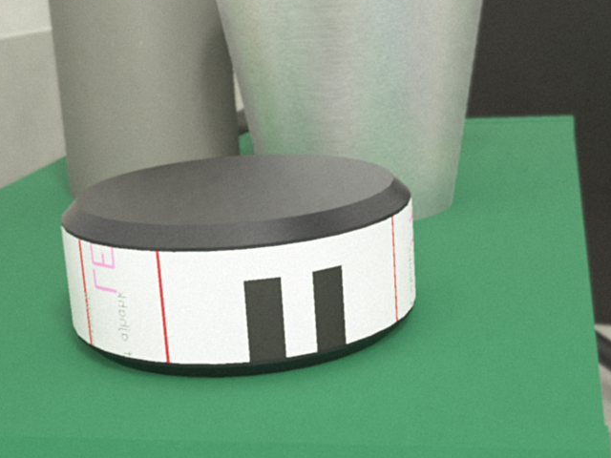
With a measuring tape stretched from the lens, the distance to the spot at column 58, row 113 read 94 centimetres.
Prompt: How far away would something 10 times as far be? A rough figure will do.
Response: It works out to 940 centimetres.

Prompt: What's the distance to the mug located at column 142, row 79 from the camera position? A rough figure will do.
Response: 32 centimetres.

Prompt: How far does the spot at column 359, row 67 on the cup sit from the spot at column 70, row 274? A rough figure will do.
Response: Straight line: 9 centimetres.

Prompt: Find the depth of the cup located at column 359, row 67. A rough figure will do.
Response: The camera is 27 centimetres from the cup located at column 359, row 67.

